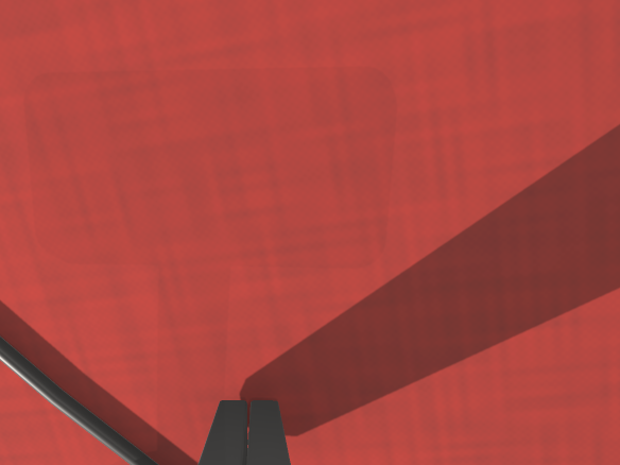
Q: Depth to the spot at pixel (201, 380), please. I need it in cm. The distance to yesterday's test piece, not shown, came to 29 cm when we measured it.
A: About 17.1 cm.
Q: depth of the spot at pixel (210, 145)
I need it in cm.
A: Roughly 14.9 cm from the viewpoint.
